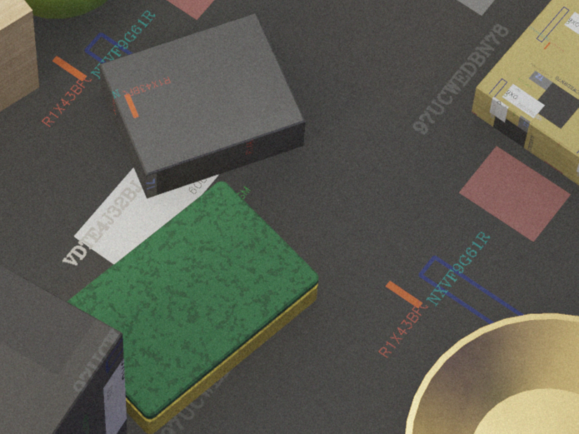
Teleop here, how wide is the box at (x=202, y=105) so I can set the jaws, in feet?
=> 0.3
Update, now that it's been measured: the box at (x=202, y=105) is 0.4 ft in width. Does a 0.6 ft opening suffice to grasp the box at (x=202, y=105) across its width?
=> yes
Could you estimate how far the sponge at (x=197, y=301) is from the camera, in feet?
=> 6.4
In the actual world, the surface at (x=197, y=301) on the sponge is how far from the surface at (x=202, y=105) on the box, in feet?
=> 0.5
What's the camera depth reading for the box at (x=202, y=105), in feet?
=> 6.6
